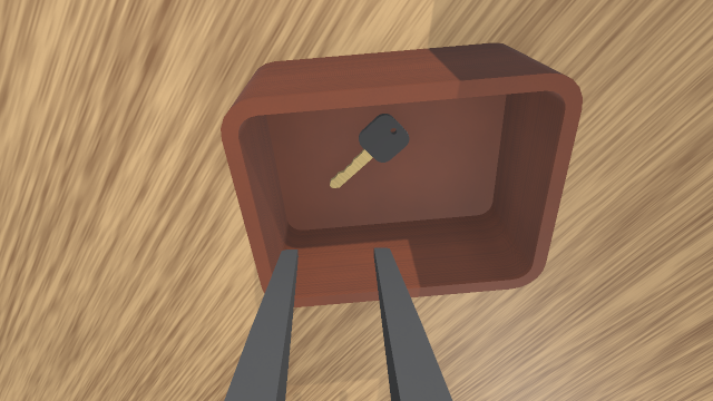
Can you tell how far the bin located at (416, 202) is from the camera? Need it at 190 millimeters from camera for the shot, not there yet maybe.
around 265 millimeters

